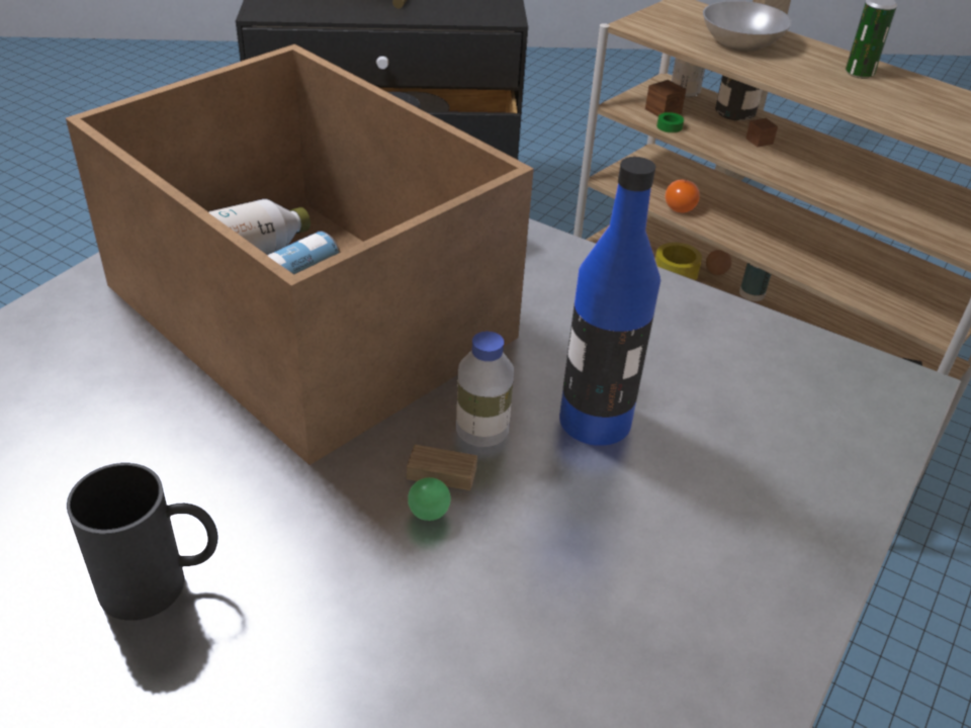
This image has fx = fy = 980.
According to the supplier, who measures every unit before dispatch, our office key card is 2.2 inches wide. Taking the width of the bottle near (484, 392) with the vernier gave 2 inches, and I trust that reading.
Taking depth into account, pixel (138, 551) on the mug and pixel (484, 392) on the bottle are 13.1 inches apart.
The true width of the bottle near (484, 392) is 2 inches.
